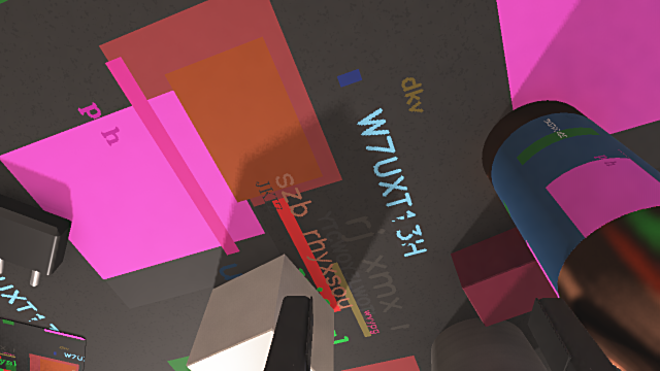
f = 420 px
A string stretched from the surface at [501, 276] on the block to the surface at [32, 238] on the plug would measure 9 inches.
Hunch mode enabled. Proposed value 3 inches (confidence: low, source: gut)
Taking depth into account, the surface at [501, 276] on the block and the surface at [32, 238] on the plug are 9 inches apart.
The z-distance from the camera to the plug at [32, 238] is 8 inches.
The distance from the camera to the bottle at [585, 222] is 5 inches.
